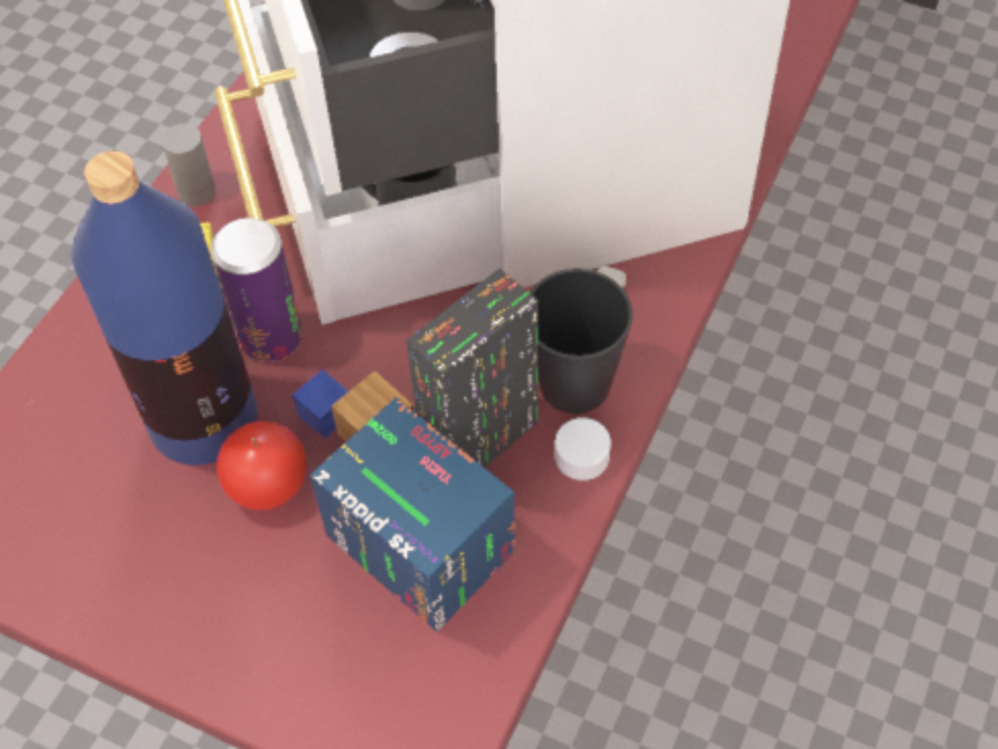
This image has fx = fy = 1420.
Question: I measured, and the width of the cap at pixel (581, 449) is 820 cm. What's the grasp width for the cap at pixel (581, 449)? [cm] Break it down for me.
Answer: 820 cm can't be right, so I'll go by the picture.
Depth ≈ 111.3 cm
Opposite edges: (557, 449), (608, 449)
Span in pixels = 608 − 557 = 51 px
True span = depth × span in pixels ÷ focal length = 111.3 × 51 ÷ 1420 = 4.0 cm
